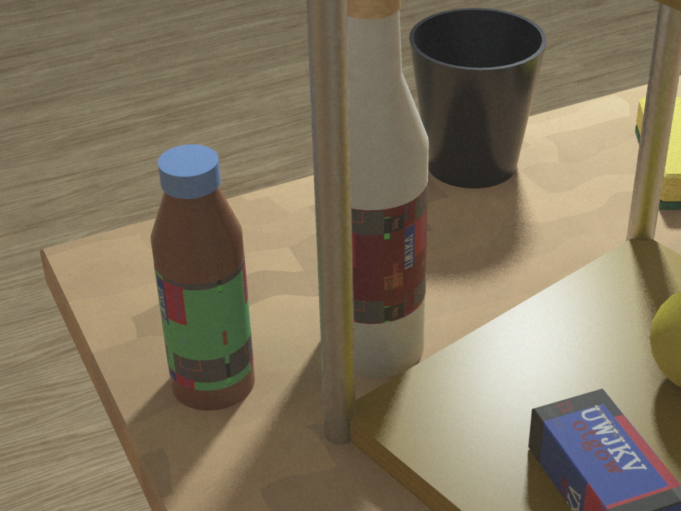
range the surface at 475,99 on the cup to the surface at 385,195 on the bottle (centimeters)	20
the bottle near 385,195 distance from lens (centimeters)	63
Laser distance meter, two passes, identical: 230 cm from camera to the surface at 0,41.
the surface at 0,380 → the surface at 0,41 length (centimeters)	96
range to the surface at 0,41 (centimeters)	230
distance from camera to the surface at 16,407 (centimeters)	150
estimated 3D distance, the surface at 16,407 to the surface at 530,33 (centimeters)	93
